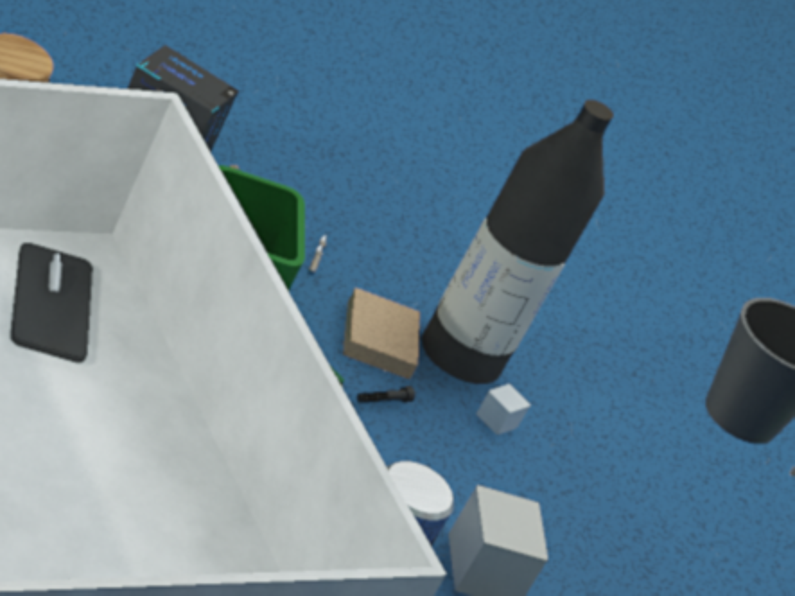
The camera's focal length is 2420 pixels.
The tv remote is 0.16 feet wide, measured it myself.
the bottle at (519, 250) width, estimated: 0.3 feet
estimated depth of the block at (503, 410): 7.6 feet
